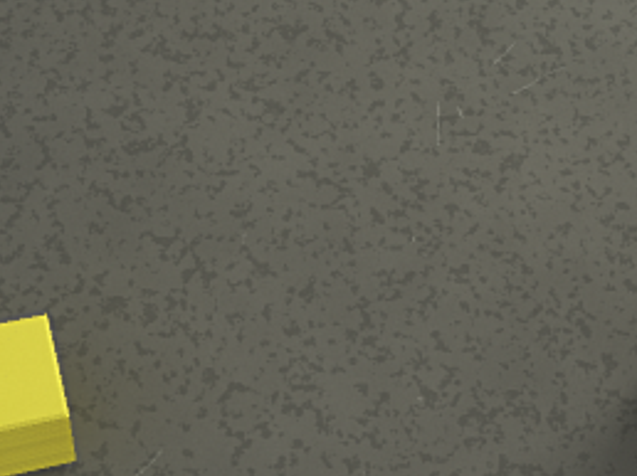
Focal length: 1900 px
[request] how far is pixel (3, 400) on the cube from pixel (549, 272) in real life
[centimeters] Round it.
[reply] 20 cm or so.
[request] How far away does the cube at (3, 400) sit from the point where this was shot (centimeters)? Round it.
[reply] It's 61 cm away.
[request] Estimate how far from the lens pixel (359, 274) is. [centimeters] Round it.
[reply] It's about 68 cm away.
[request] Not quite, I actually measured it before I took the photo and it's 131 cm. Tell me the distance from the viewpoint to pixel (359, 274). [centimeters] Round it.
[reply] You said it's 131 cm.
